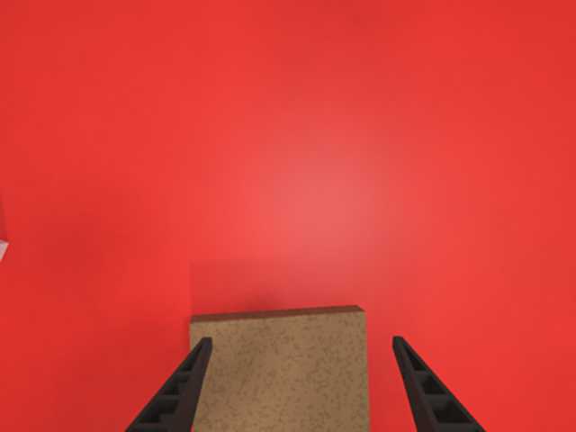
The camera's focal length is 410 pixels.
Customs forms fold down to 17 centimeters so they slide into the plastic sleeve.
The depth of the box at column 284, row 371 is 28.7 centimeters.
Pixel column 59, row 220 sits 29.5 centimeters from the camera.
